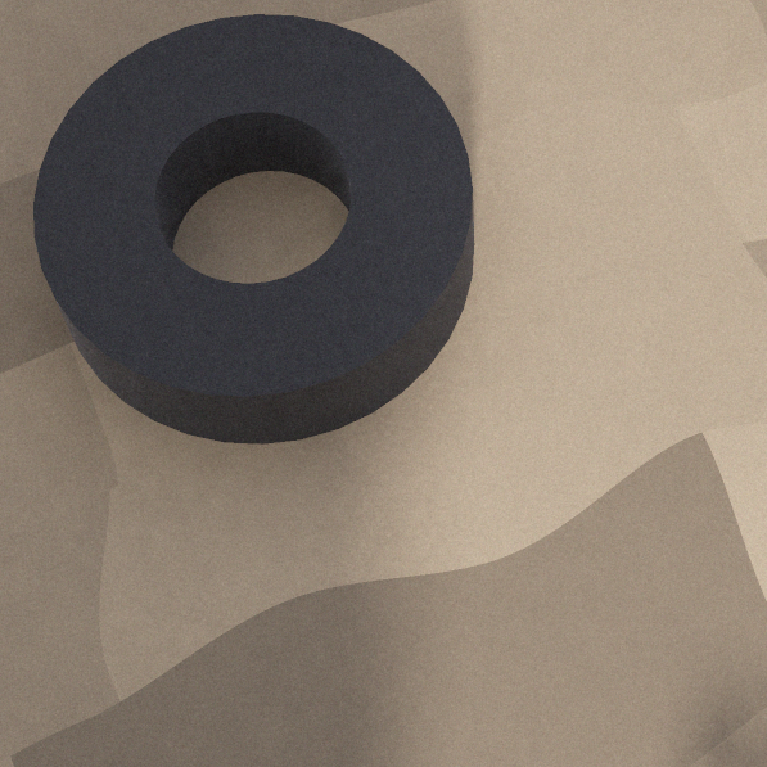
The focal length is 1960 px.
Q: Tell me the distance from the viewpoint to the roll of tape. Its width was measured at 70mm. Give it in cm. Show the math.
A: Physical size ≈ 7.0 cm (given)
Opposite edges: (34, 229), (473, 229)
Size in pixels = 473 − 34 = 439 px
Depth = focal length × physical size / size in pixels = 1960 × 7.0 / 439 = 31.3 cm
